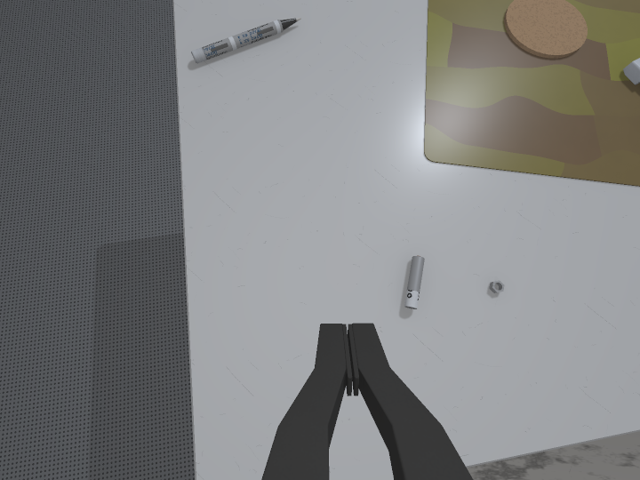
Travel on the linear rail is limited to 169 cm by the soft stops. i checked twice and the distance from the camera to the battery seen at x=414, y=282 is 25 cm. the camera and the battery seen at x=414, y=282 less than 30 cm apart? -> yep
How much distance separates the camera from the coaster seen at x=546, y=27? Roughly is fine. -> 34 cm
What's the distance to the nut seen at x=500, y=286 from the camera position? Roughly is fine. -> 26 cm
